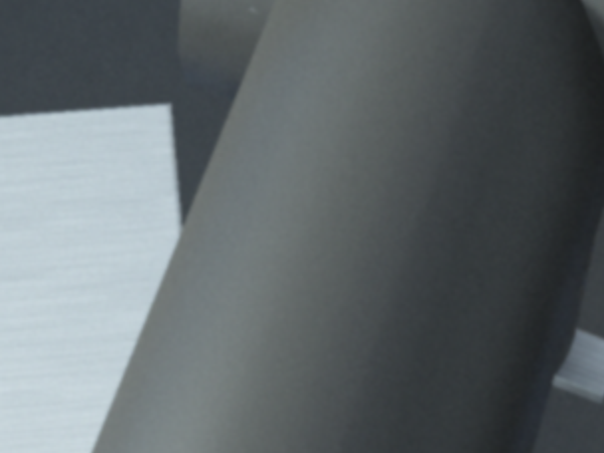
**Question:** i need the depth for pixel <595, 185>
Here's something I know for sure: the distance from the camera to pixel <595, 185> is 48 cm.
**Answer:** 48 cm.

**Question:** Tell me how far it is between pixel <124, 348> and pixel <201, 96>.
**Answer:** 112.3 cm.

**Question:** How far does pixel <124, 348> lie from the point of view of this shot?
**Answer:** 122.9 cm.

